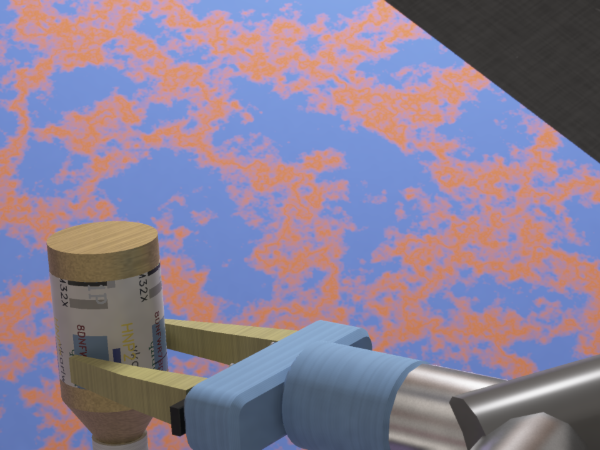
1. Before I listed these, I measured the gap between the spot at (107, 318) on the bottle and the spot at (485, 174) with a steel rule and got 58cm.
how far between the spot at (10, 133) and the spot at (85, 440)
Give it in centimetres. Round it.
36
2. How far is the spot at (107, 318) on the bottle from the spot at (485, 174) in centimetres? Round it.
58
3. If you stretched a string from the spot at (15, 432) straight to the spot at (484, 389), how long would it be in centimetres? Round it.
57
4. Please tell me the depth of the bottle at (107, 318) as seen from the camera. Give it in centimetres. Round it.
123
